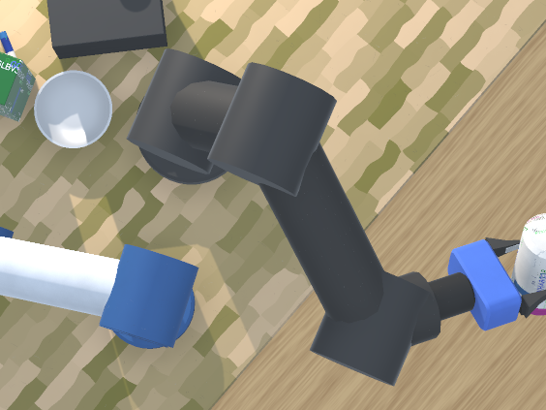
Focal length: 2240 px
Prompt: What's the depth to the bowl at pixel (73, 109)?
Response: 281 cm.

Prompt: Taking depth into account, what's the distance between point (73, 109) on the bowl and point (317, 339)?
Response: 47 cm.

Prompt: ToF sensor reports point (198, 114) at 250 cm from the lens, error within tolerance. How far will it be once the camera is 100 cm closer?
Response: 150 cm.

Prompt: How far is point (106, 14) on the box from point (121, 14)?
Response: 2 cm.

